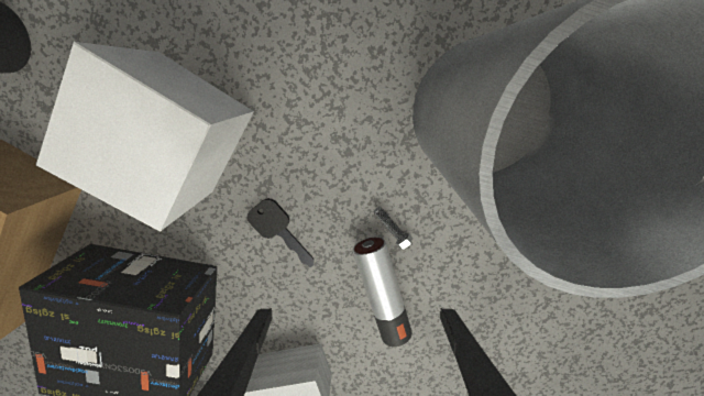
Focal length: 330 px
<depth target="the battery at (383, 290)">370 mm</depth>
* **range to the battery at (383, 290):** 370 mm
